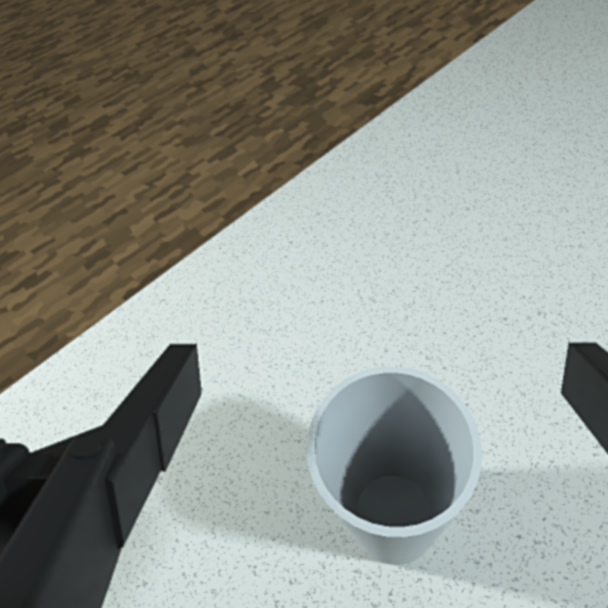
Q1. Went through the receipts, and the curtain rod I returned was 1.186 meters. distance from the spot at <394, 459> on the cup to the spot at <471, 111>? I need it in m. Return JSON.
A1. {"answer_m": 0.357}

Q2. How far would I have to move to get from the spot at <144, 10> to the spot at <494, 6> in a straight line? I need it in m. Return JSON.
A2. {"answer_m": 1.634}

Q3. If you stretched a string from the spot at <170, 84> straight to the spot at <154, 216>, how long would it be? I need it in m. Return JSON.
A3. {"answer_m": 0.762}

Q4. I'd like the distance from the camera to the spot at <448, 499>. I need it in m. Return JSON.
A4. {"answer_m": 0.227}

